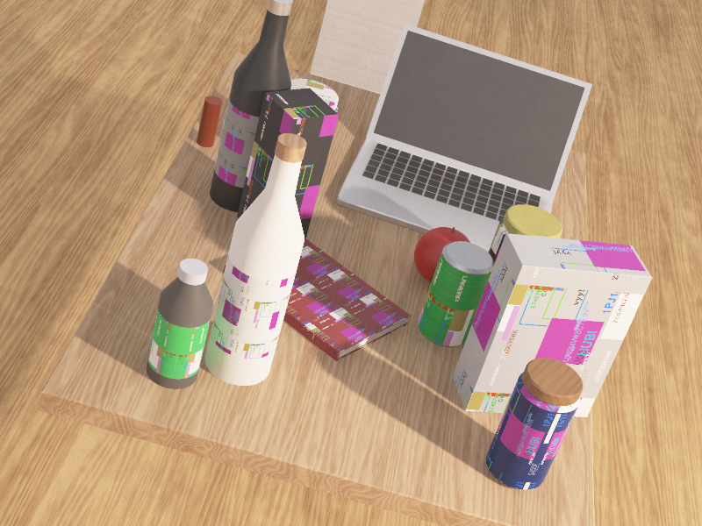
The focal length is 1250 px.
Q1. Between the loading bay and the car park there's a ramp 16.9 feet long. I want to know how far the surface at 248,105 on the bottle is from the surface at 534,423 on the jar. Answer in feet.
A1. 1.9

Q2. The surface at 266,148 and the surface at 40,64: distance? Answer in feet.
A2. 6.6

